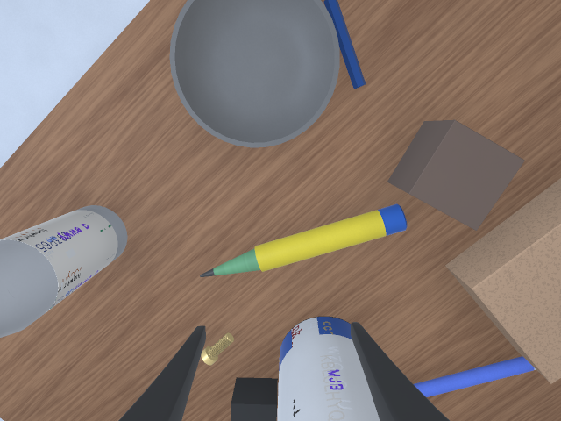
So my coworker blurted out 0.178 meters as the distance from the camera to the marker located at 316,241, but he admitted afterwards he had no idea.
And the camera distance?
About 0.236 meters.

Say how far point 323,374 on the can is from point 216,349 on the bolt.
About 0.095 meters.

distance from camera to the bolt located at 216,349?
About 0.265 meters.

